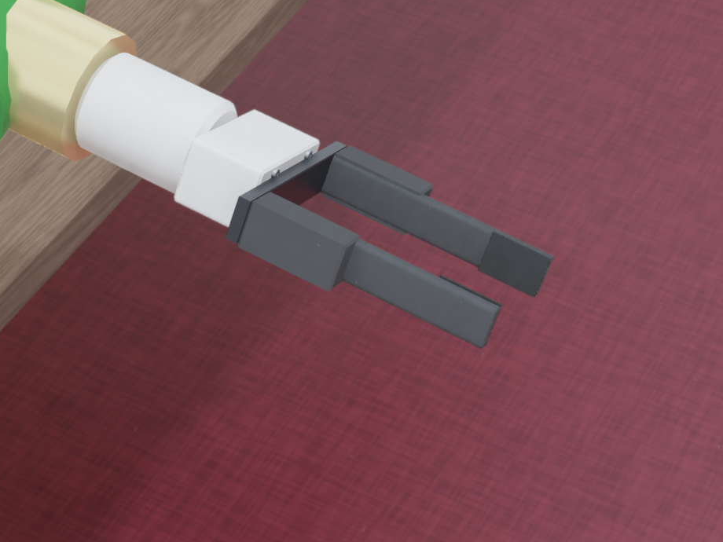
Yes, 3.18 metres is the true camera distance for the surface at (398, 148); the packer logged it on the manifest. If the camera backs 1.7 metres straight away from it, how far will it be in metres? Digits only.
4.88
